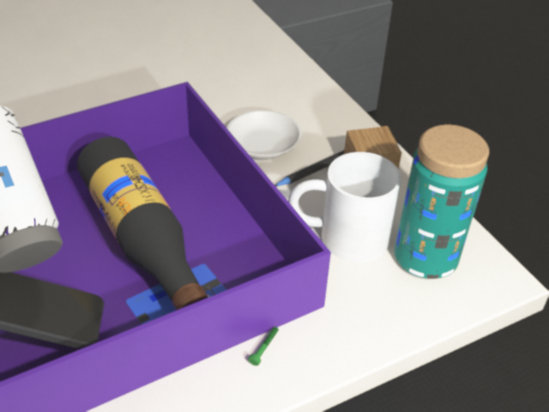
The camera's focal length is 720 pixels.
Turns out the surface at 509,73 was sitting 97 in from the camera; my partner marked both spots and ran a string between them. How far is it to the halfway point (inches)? That would be 48.5 in.
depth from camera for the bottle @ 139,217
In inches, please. 26.6 in.
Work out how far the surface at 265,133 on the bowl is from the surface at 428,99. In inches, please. 62 in
